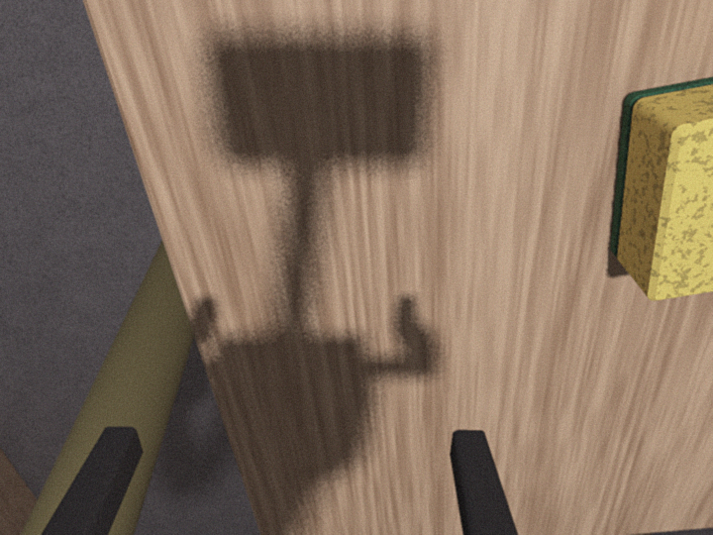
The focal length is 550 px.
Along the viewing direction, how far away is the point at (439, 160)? 0.21 m.
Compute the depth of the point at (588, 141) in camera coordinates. 0.208 m.
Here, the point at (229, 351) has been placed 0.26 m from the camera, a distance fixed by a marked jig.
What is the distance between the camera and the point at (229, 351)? 0.26 m.
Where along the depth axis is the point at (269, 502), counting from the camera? 0.329 m.
